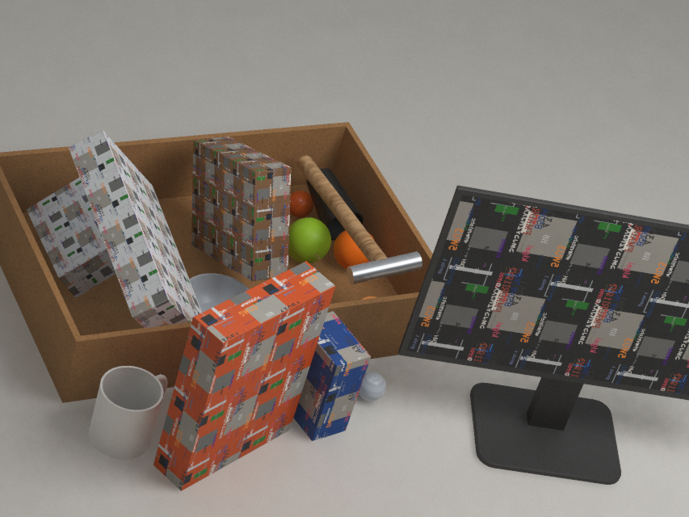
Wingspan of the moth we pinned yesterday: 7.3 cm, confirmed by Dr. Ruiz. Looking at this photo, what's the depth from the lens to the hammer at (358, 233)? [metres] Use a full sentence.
The camera is separated from the hammer at (358, 233) by 3.34 m.
